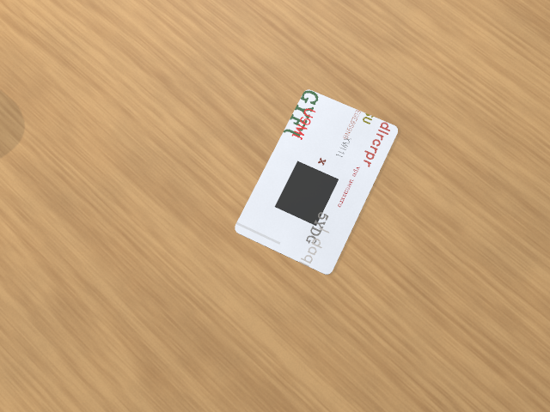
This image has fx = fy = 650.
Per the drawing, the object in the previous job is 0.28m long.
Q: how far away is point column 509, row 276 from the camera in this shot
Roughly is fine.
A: 0.31m
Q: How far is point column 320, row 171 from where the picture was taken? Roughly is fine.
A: 0.33m
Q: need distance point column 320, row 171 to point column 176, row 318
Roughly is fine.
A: 0.1m
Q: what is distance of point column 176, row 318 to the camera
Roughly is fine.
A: 0.32m
